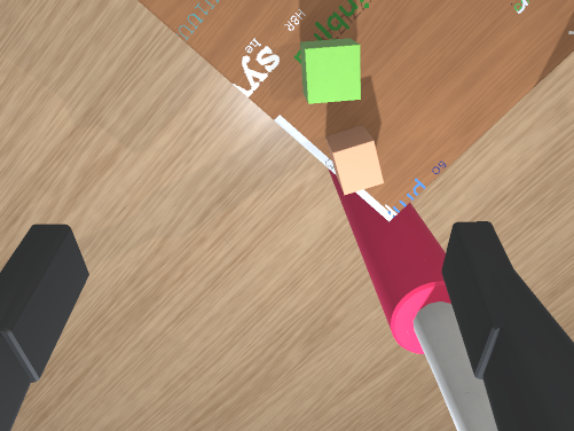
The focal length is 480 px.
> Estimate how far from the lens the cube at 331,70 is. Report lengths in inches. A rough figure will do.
Somewhere near 13 in.
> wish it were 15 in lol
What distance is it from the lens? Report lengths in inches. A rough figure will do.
Roughly 13 in from the viewpoint.
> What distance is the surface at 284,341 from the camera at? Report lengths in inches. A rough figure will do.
Depth: 54 in.
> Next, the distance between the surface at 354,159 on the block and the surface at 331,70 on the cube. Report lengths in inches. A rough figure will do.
Straight line: 3 in.
